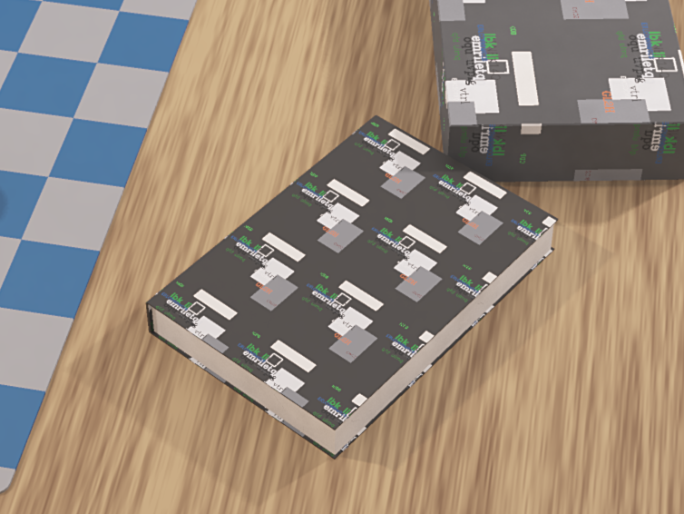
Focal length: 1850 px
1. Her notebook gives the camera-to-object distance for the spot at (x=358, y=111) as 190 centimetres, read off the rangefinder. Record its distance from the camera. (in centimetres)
190
